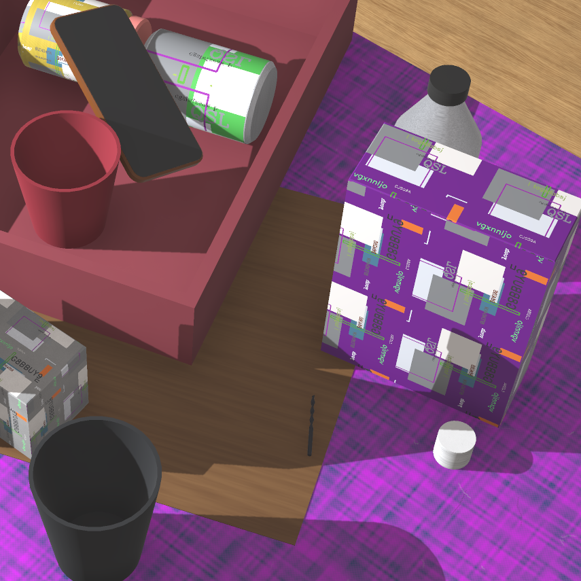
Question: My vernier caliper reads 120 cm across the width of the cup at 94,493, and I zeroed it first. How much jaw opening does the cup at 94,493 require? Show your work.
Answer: 120 cm can't be right, so I'll go by the picture.
Distance ≈ 104.9 cm
Opposite edges: (42, 521), (161, 477)
Span in the image = √((161 − 42)² + (521 − 477)²) = 127 px
Focal length ≈ 1570 px
Physical span = distance × span in the image ÷ focal length = 104.9 × 127 ÷ 1570 = 8.5 cm
